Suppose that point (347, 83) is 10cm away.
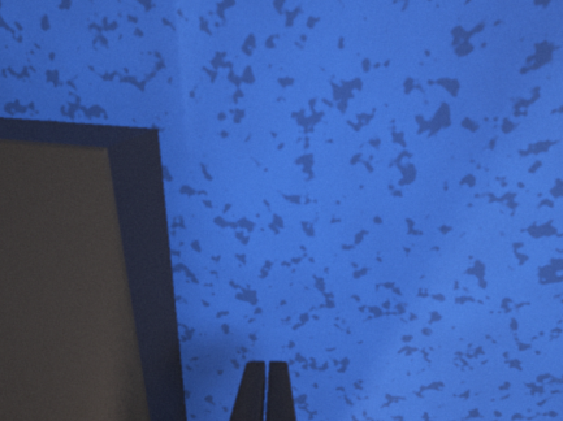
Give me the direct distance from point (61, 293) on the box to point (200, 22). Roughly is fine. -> Point (61, 293) on the box and point (200, 22) are 9cm apart.
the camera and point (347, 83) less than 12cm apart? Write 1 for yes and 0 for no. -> 1
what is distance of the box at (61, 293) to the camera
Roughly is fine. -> The distance between the lens and the box at (61, 293) is 11cm.
